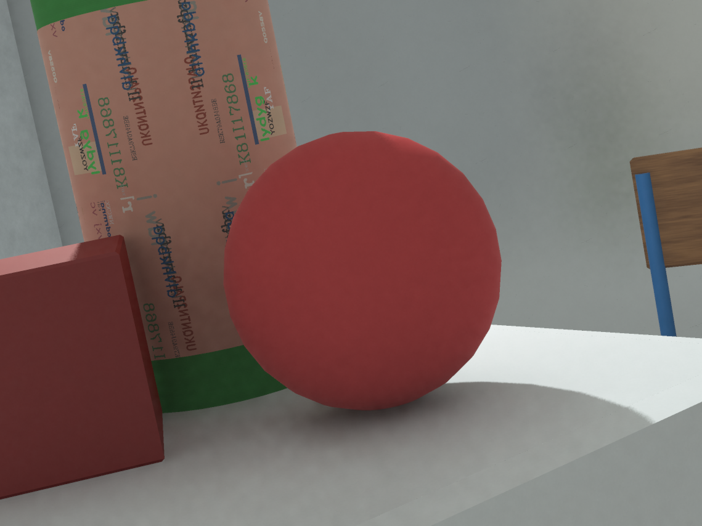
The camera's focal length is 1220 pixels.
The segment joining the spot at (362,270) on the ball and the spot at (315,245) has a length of 1.2 centimeters.
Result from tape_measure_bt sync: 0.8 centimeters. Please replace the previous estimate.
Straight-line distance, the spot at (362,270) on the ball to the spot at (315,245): 0.8 centimeters.
